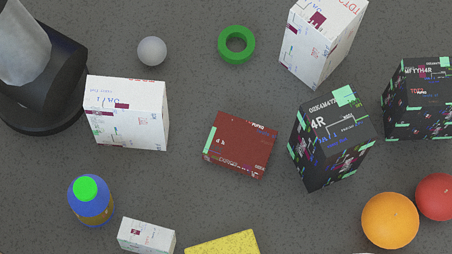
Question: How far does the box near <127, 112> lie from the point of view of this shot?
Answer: Looks like 1.23 meters.

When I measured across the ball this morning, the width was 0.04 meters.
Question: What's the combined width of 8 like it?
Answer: Going by the figure you gave, it's 0.32 meters.

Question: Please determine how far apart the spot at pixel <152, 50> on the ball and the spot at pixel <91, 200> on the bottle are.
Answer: 0.24 meters

